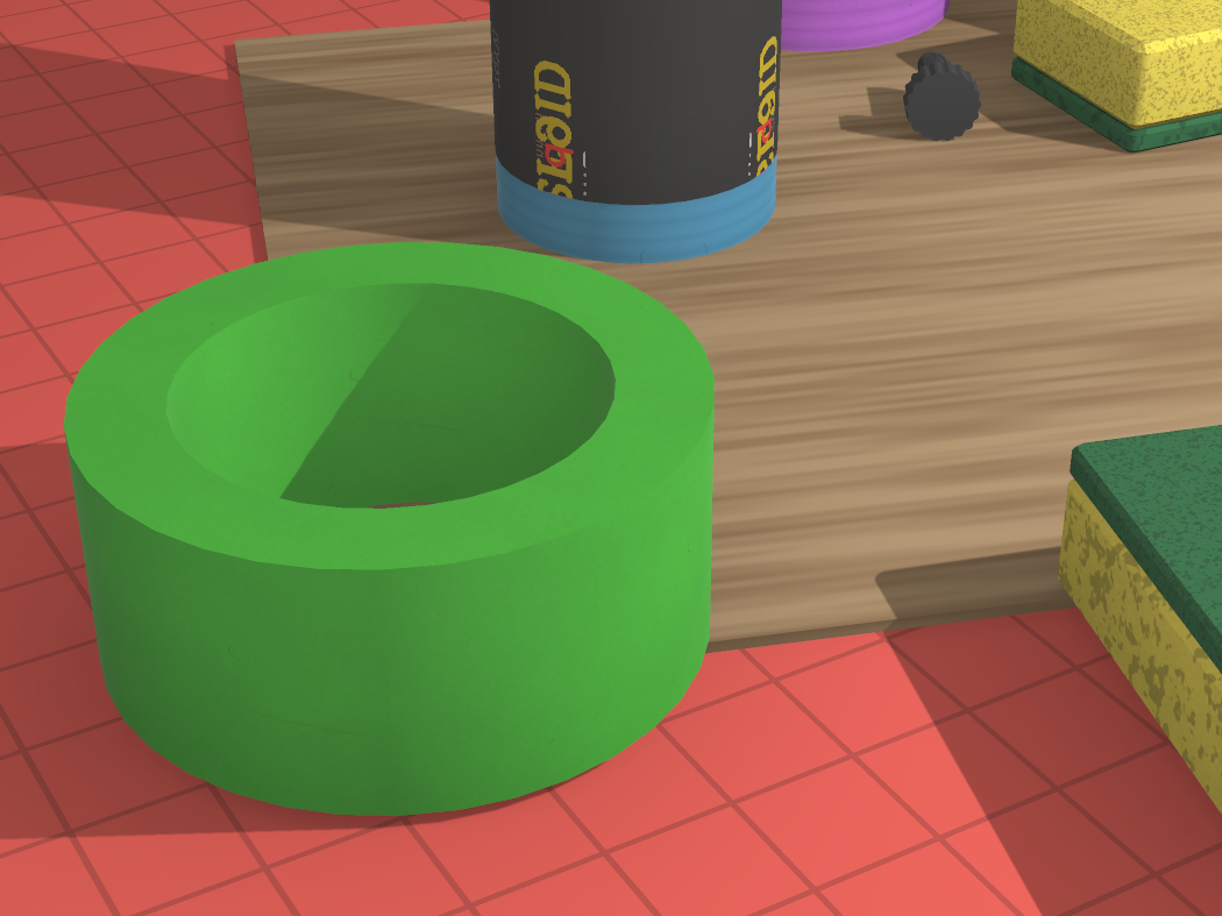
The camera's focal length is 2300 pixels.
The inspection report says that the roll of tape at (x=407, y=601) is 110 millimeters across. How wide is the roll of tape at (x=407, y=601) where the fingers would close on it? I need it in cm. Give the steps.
Actual span: about 11.0 cm (your figure)
Answer: 11.0 cm
